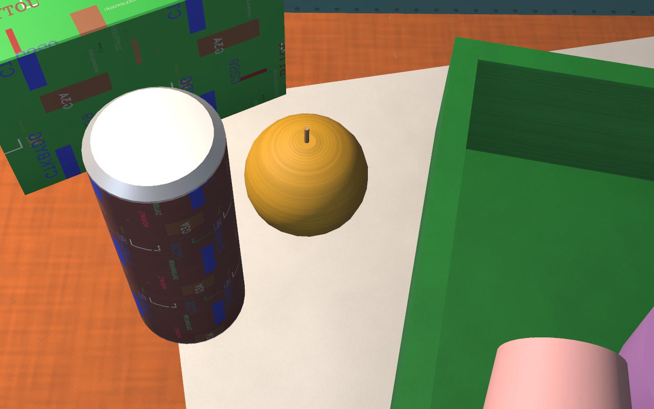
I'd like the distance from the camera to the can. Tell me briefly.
Somewhere near 311 mm.
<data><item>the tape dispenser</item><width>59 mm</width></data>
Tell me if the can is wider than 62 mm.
Nope
